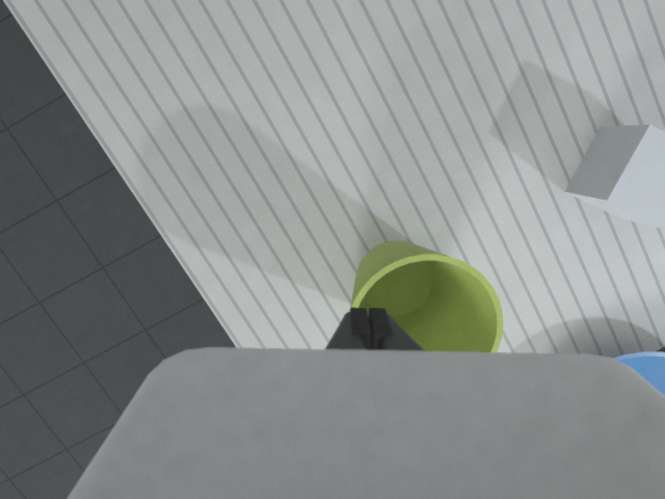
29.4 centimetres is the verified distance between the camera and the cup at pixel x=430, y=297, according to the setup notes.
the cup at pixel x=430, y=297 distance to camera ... 29.4 centimetres
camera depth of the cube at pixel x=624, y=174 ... 24.4 centimetres
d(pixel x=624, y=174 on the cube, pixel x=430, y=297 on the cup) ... 12.8 centimetres
